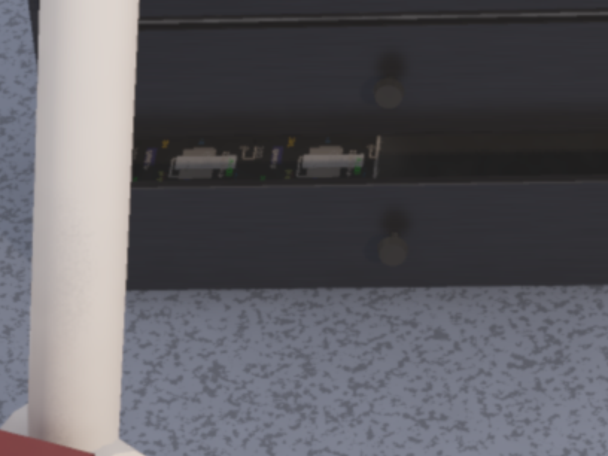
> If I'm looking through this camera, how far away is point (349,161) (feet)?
10.3
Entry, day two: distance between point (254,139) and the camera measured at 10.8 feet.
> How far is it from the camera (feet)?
10.8
